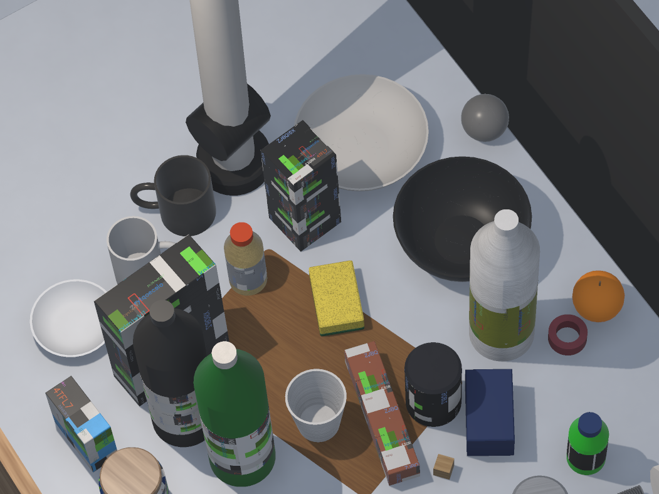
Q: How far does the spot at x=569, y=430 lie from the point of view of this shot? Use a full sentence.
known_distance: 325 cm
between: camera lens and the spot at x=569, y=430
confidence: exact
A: The depth of the spot at x=569, y=430 is 325 cm.
